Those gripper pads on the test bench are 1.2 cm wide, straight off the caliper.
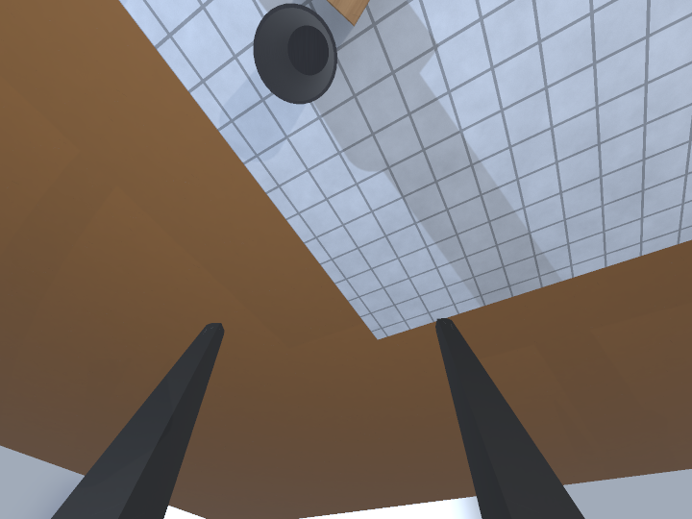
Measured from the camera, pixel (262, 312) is 171.8 cm away.
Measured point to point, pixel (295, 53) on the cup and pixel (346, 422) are 265.6 cm apart.
